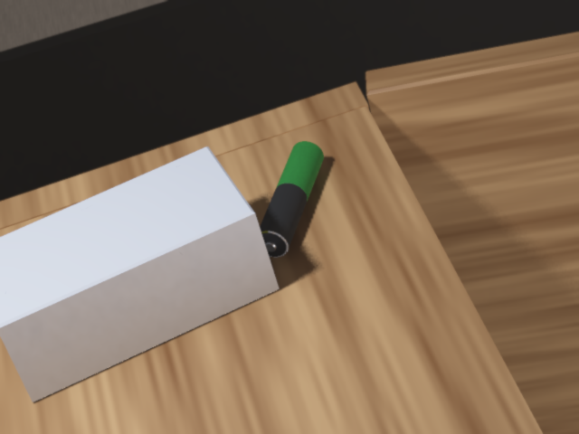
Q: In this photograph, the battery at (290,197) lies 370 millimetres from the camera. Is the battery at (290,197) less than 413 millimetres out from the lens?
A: yes
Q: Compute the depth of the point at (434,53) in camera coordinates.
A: 1209 millimetres
